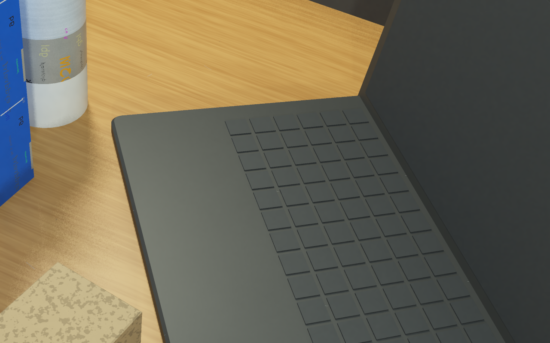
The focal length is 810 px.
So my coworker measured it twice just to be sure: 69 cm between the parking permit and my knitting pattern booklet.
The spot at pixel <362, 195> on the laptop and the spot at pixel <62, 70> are 22.5 cm apart.
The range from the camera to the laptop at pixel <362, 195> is 56.3 cm.
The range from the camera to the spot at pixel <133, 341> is 40.6 cm.
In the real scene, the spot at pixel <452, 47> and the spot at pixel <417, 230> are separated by 12.4 cm, point to point.
